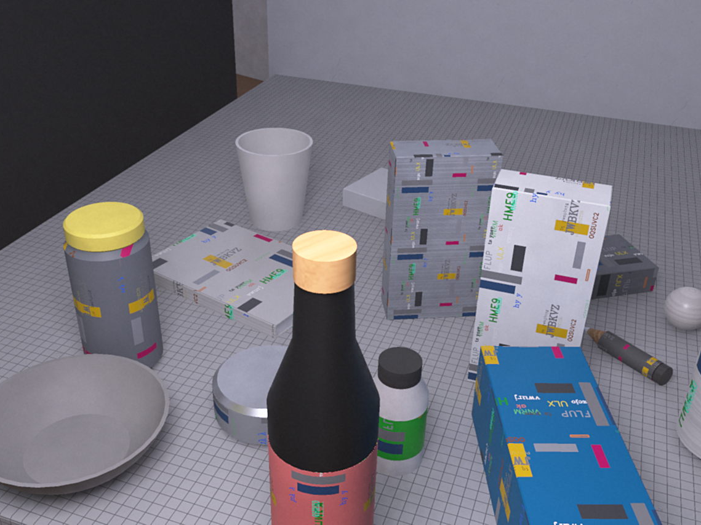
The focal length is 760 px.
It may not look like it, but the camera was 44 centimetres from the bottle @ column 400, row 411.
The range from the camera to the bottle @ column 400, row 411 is 44 centimetres.
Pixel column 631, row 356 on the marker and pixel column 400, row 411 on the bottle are 21.3 centimetres apart.
